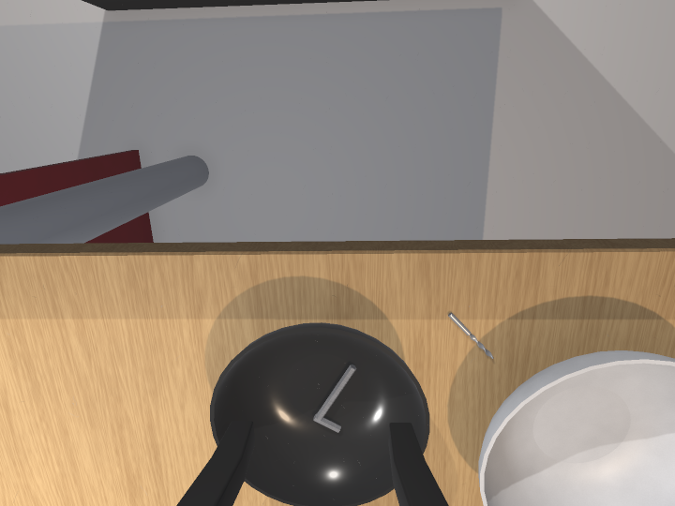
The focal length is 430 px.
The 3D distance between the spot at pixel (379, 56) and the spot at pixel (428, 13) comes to 15.3 cm.
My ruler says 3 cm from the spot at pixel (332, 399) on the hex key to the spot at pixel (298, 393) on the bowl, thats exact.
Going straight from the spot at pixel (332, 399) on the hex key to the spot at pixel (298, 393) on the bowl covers 3 cm.
